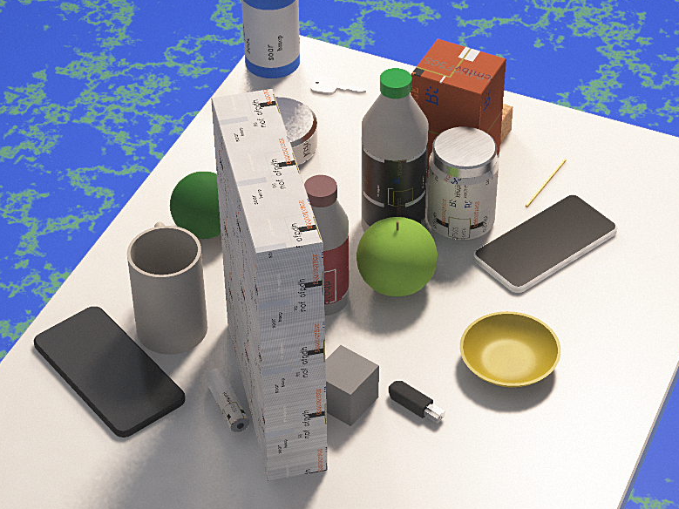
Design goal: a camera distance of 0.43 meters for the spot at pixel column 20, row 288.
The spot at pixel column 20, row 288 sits 2.68 meters from the camera.
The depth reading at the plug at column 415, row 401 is 1.58 meters.
